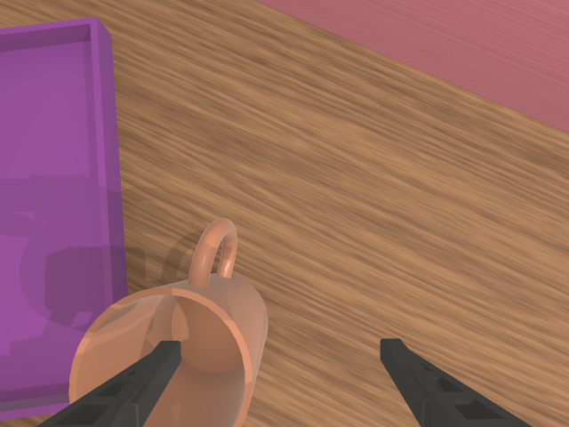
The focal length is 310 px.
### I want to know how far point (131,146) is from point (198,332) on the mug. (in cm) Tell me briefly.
Estimated: 15.8 centimeters.

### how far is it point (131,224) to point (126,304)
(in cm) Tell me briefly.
roughly 12.9 centimeters

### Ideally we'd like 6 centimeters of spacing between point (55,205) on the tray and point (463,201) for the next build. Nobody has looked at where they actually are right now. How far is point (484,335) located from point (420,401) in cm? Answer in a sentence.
I get 19.1 centimeters.

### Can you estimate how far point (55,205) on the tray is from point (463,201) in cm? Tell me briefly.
About 32.3 centimeters, straight-line.

